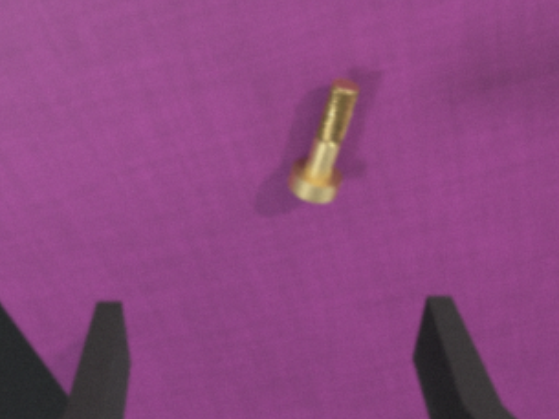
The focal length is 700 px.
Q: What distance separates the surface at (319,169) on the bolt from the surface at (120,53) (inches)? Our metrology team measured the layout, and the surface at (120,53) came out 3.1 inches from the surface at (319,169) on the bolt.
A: 3.1
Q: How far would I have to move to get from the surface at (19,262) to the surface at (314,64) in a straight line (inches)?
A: 5.7
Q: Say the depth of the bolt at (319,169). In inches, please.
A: 9.9
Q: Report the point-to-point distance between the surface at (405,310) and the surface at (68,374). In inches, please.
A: 6.3
